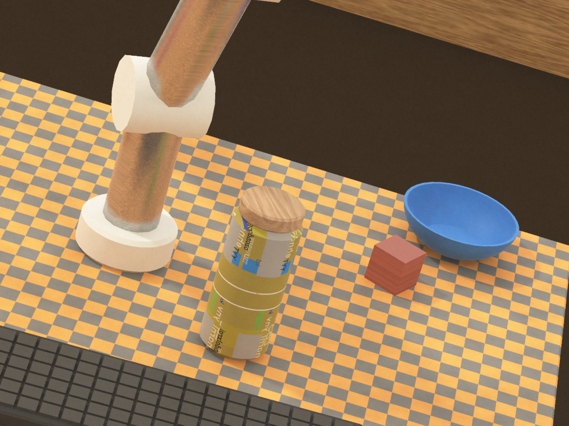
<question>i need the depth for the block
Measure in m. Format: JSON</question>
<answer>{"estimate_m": 2.53}</answer>
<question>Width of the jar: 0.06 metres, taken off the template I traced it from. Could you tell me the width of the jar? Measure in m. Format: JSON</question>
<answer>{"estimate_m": 0.06}</answer>
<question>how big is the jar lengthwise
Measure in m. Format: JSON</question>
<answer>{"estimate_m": 0.15}</answer>
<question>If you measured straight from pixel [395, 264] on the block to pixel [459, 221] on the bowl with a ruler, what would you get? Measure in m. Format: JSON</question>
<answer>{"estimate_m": 0.17}</answer>
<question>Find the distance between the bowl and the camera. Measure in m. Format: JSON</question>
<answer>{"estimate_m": 2.58}</answer>
